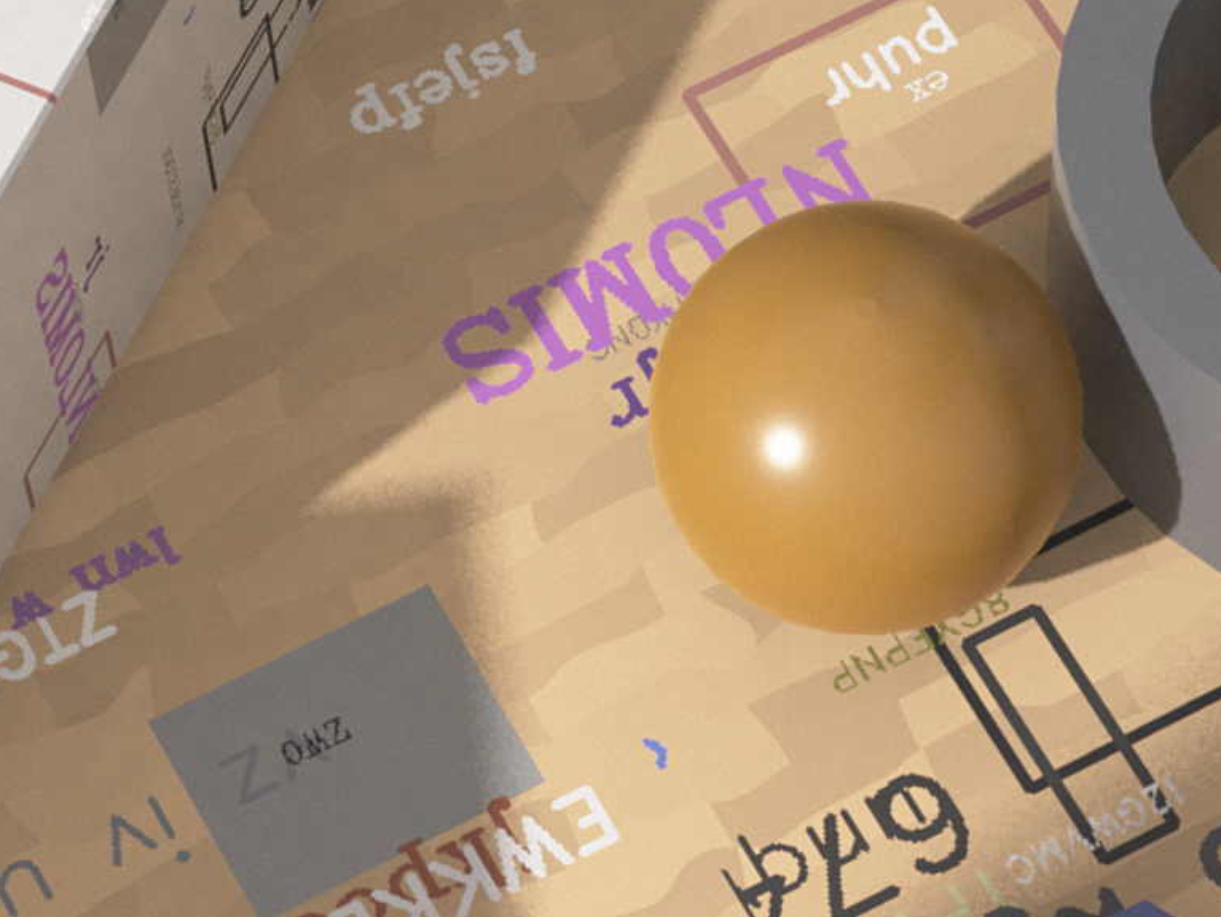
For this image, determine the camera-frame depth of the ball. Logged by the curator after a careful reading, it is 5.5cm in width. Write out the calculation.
Real span ≈ 5.5 cm, as given
Edges: (649, 417), (1081, 417)
Apparent span = 1081 − 649 = 432 px
Focal length ≈ 5970 px
Distance from the camera = focal length × real span ÷ apparent span = 5970 × 5.5 ÷ 432 = 76.0 cm
